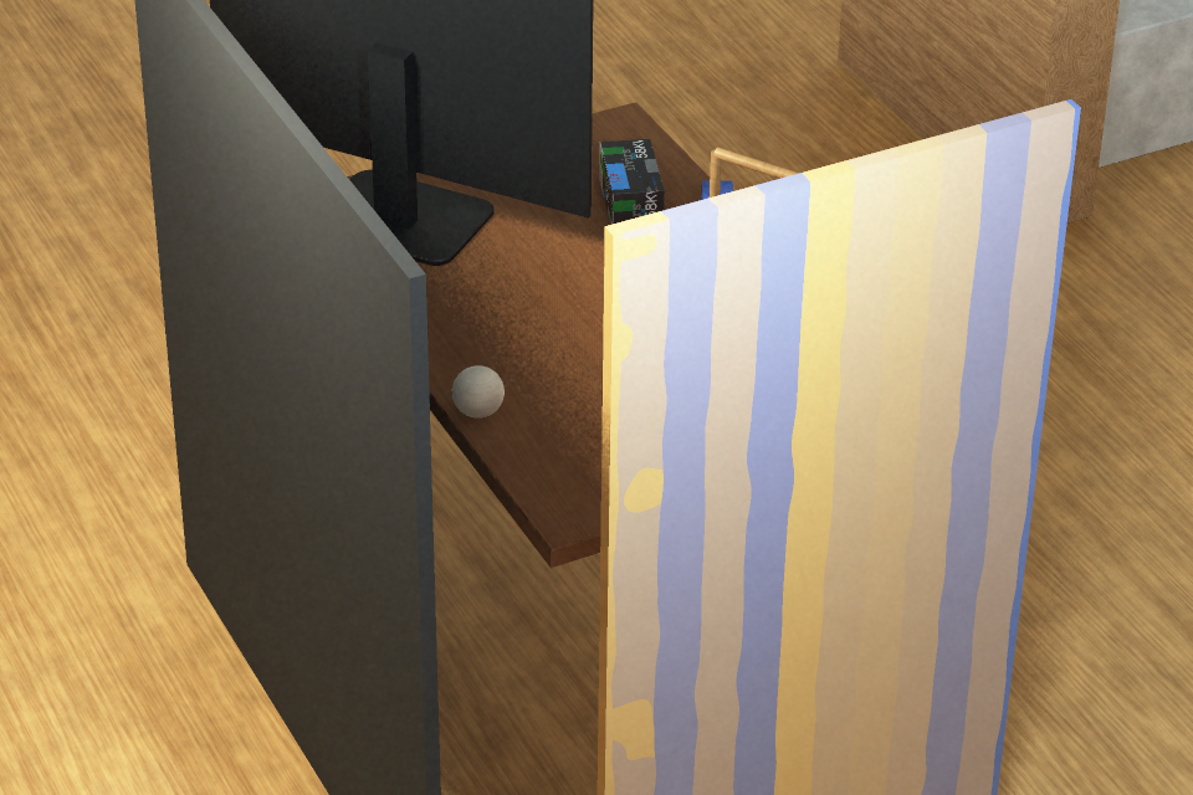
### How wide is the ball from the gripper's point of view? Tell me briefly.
0.06 m or so.

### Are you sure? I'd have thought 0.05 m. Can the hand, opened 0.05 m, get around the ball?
No.

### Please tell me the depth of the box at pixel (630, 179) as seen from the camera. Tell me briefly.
Maybe 4.24 m.

